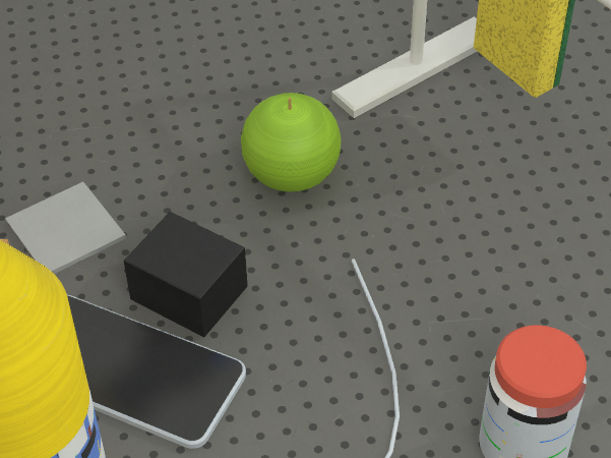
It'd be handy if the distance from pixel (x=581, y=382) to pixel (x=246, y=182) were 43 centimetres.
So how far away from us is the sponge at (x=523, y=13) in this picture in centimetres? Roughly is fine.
about 97 centimetres
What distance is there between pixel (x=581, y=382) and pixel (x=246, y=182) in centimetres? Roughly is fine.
about 35 centimetres
